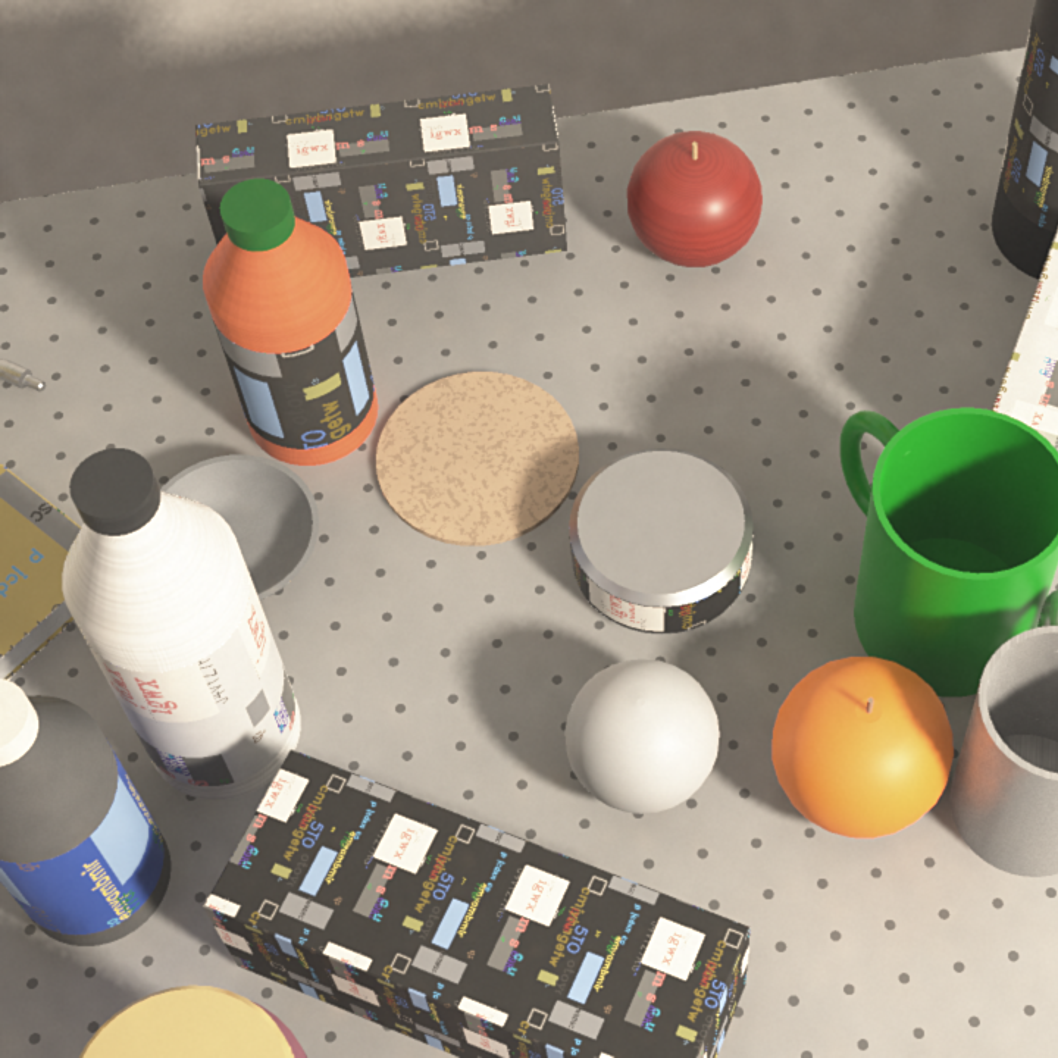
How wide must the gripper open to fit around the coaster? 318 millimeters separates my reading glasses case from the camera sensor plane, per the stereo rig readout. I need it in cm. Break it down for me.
Depth ≈ 98.7 cm
Edges: (376, 459), (578, 459)
Apparent span = 578 - 376 = 202 px
Focal length ≈ 2030 px
Actual span = depth * apparent span / focal length = 98.7 * 202 / 2030 = 9.8 cm
